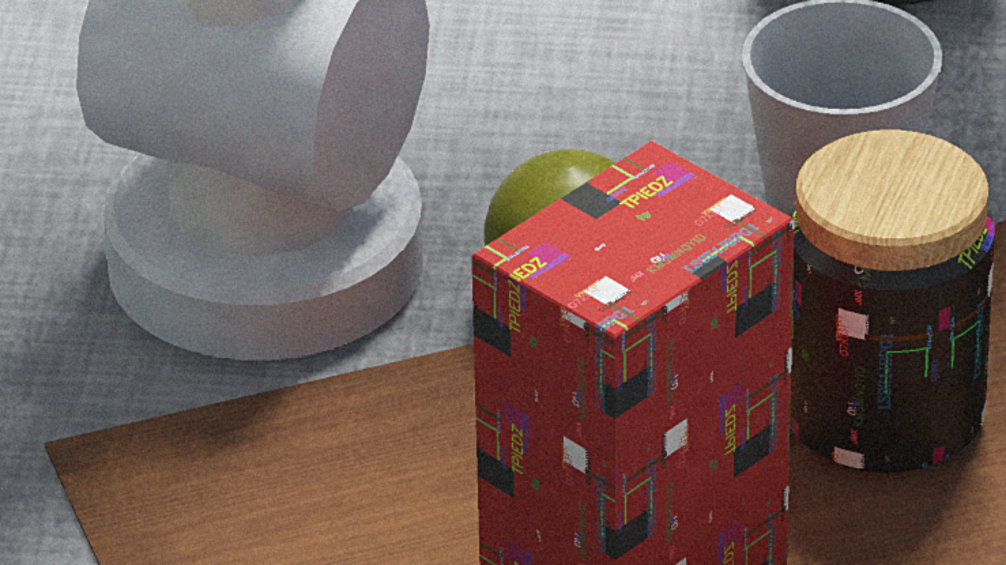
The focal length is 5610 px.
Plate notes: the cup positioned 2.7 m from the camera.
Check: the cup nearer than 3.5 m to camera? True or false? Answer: True
